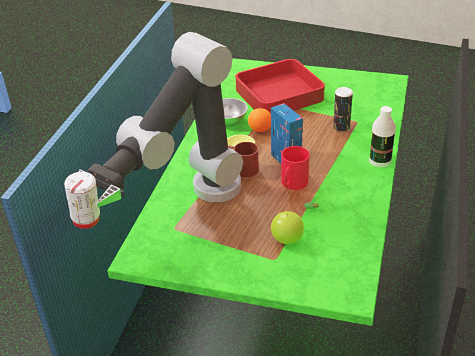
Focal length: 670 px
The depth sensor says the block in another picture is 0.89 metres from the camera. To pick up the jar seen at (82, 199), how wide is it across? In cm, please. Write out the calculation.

Depth ≈ 152.7 cm
Endpoints: (67, 202), (97, 198)
Span in pixels = √((97 − 67)² + (202 − 198)²) = 30 px
Physical span = depth × span in pixels ÷ focal length = 152.7 × 30 ÷ 670 = 6.8 cm
